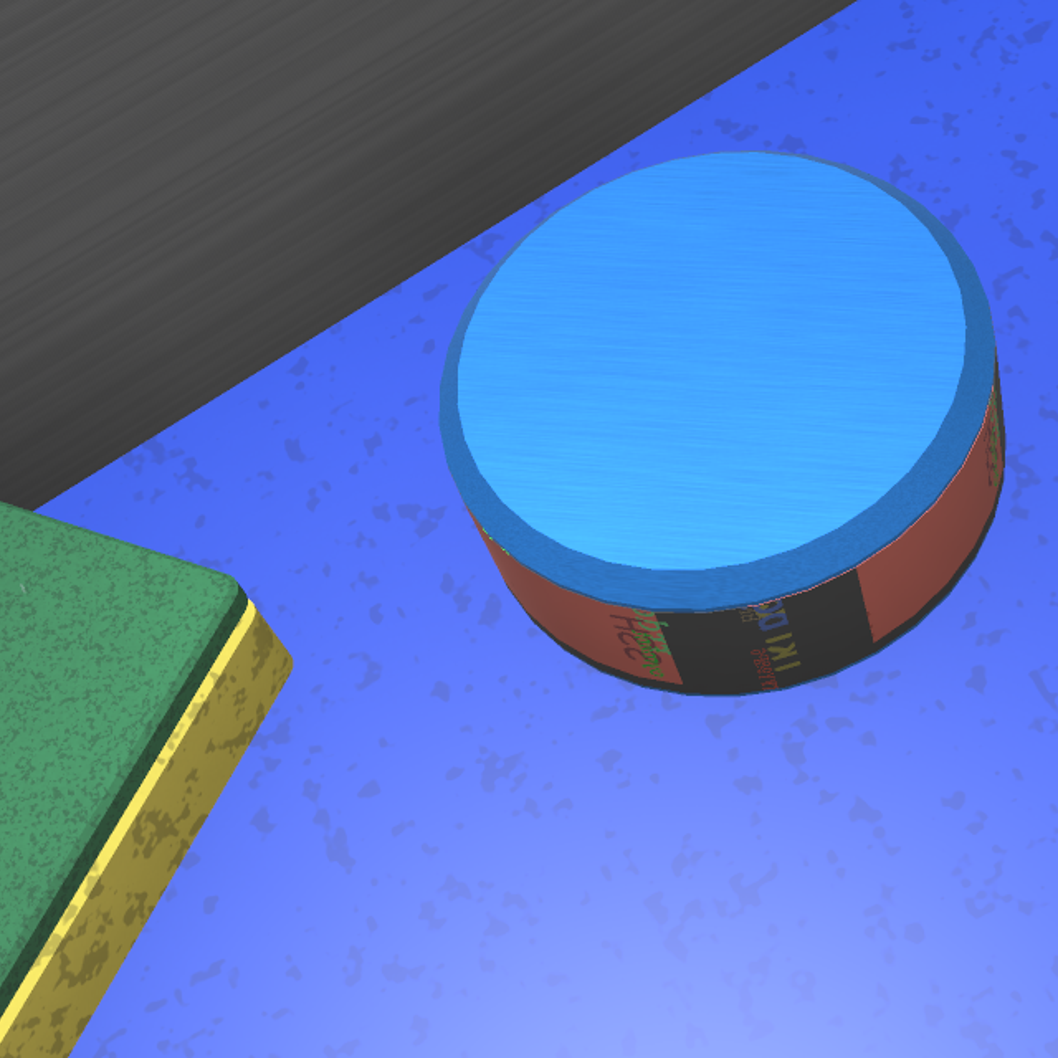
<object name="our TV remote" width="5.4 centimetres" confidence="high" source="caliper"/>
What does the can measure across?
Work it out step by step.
Depth ≈ 30.7 cm
Opposite edges: (481, 534), (989, 309)
Apparent span = √((989 − 481)² + (534 − 309)²) = 556 px
Focal length ≈ 2090 px
Real span = depth × apparent span / focal length = 30.7 × 556 / 2090 = 8.2 cm
